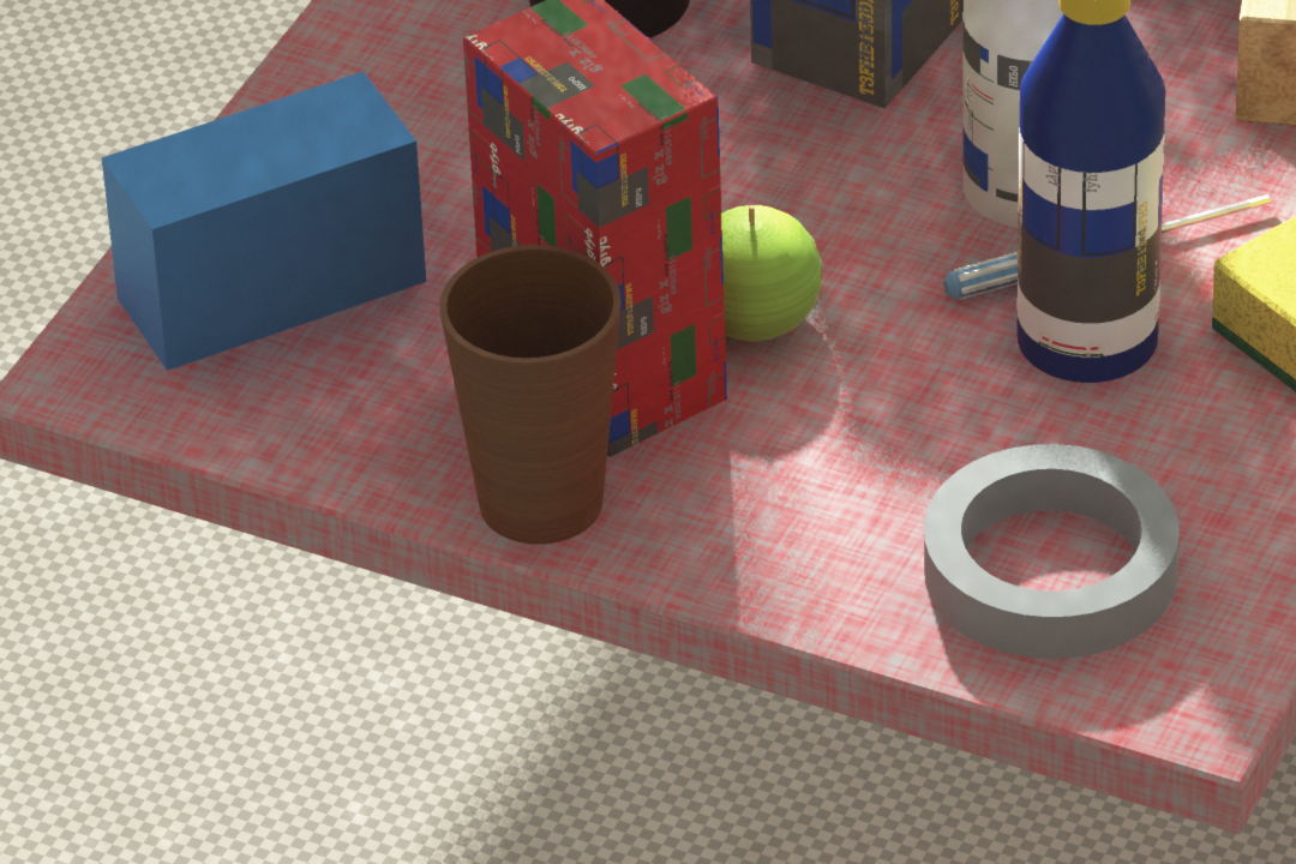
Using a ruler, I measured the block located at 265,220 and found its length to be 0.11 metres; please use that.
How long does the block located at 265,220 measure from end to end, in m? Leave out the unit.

0.11

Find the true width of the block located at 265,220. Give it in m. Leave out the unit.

0.08

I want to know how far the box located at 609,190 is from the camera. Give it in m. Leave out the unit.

2.07

